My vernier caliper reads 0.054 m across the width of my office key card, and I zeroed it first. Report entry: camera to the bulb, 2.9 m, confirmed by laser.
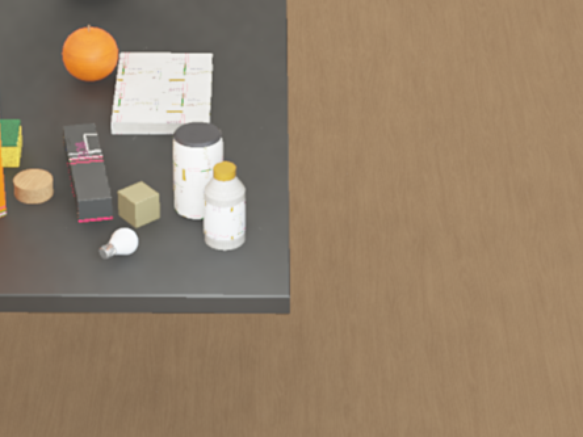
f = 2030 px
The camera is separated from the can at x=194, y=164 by 2.94 m.
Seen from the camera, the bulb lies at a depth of 2.9 m.
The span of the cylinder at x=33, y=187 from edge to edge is 0.05 m.
